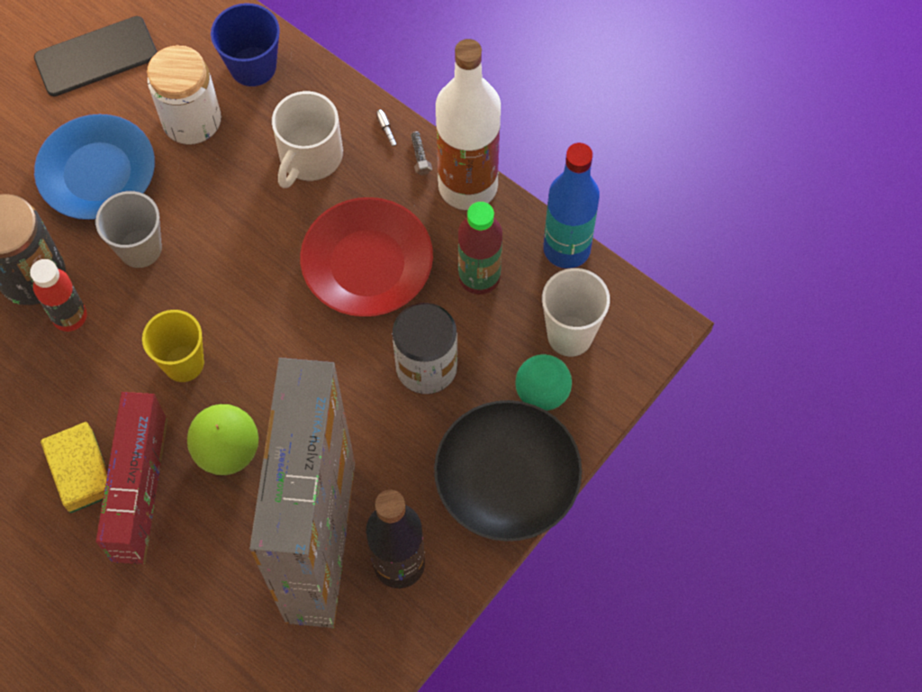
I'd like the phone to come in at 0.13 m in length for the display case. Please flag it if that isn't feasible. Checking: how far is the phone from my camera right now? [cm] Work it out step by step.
True size ≈ 15.1 cm
Opposite edges: (41, 75), (149, 36)
Size in pixels = sqrt((149 - 41)^2 + (75 - 36)^2) = 115 px
Focal length ≈ 1540 px
Depth = focal length * true size / size in pixels = 1540 * 15.1 / 115 = 202.2 cm
